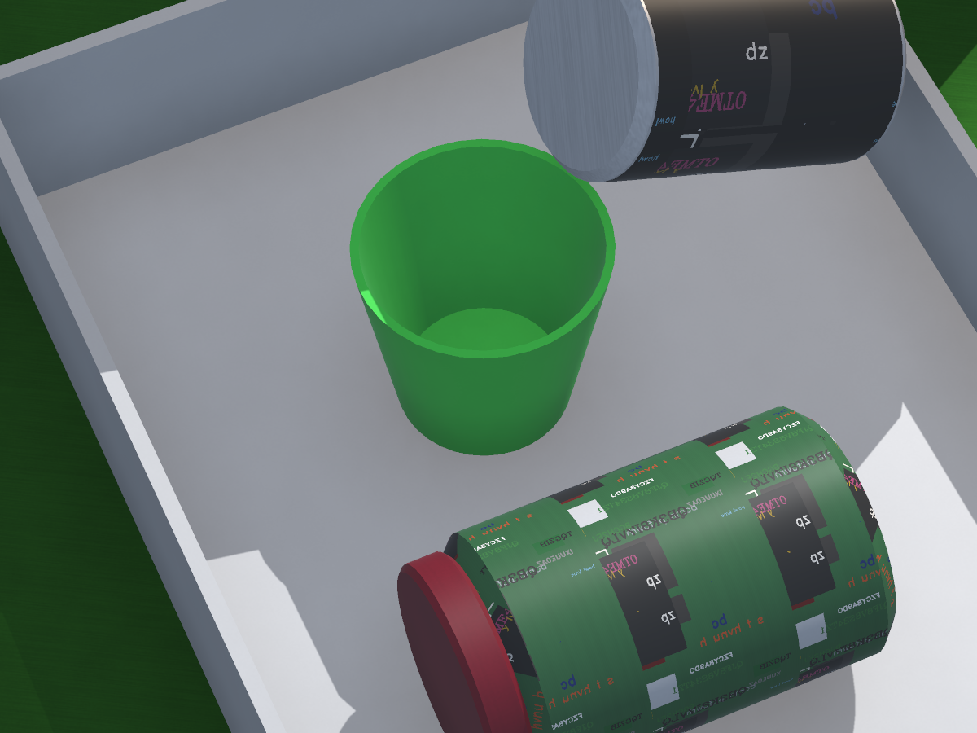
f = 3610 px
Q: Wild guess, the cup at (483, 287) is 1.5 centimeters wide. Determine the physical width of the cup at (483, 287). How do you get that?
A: Distance from the camera ≈ 117.8 cm
Endpoints: (350, 251), (592, 332)
Span in pixels = √((592 − 350)² + (332 − 251)²) = 255 px
Physical span = distance from the camera × span in pixels ÷ focal length = 117.8 × 255 ÷ 3610 = 8.3 cm
